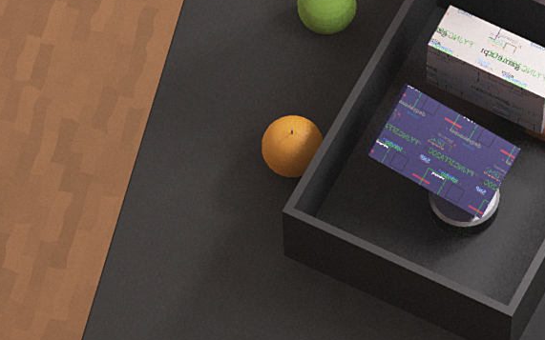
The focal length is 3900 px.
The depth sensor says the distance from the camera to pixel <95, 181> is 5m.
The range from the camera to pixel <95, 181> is 5m.
